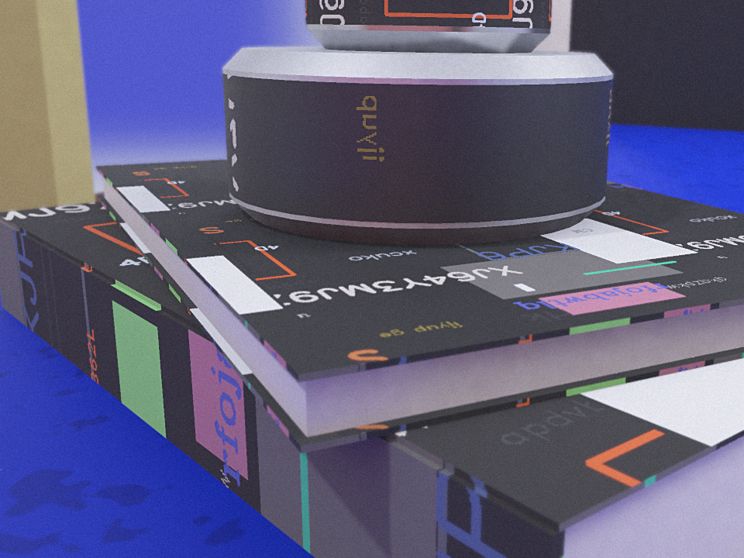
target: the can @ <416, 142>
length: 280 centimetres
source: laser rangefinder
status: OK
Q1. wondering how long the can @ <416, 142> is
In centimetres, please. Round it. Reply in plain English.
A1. About 8 centimetres, going by the photo. Is 280 centimetres a typo?

